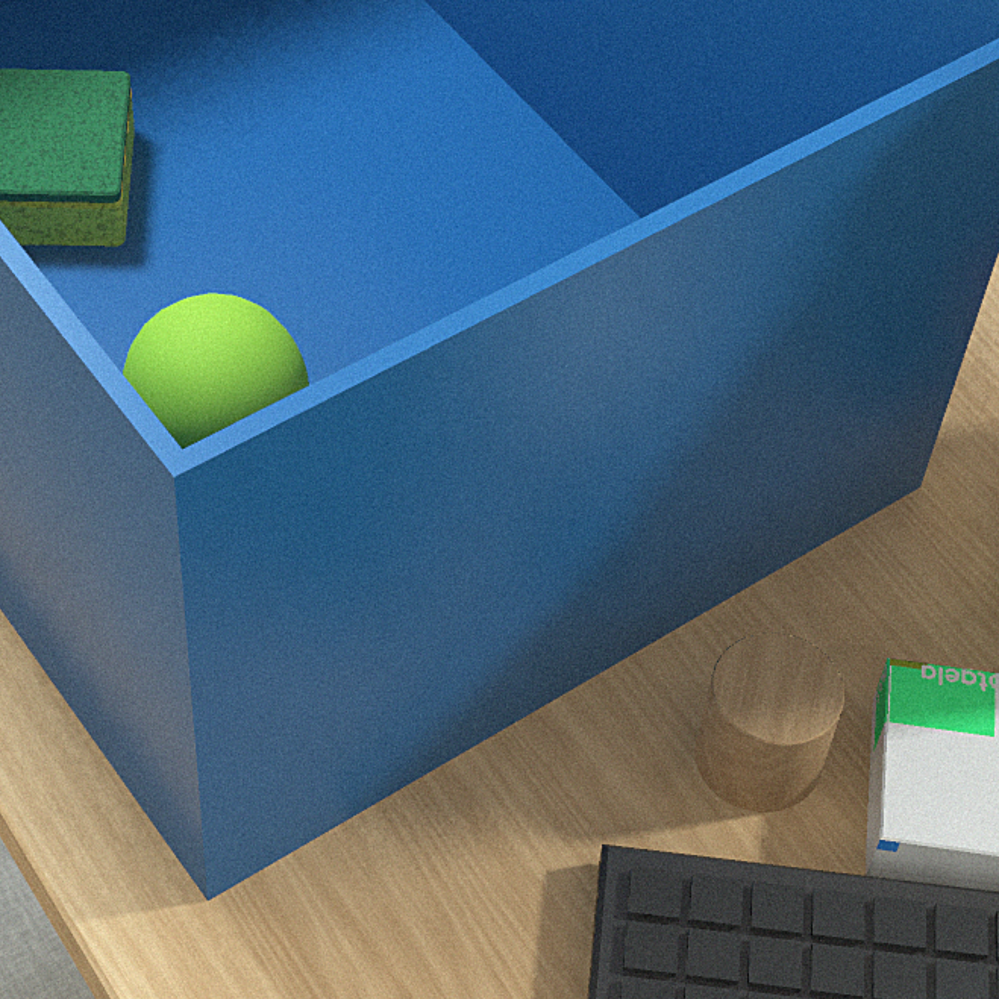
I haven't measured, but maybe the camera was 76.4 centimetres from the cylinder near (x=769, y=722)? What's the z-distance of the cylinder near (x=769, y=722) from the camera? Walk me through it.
Physical size ≈ 5.9 cm
Opposite edges: (747, 810), (791, 636)
Size in pixels = sqrt((791 - 747)^2 + (810 - 636)^2) = 179 px
Focal length ≈ 2440 px
Depth = focal length * physical size / size in pixels = 2440 * 5.9 / 179 = 80.4 cm
